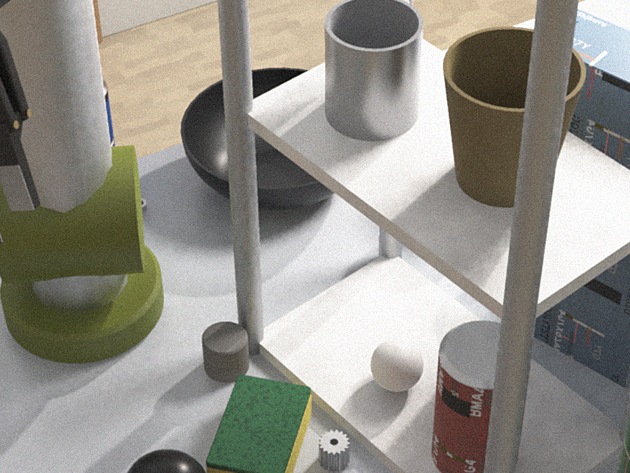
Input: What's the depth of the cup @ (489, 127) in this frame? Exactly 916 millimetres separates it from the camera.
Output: 916 millimetres
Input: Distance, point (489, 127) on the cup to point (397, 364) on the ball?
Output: 288 millimetres
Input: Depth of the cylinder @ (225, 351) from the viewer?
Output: 1175 millimetres
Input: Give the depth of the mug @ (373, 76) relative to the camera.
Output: 986 millimetres
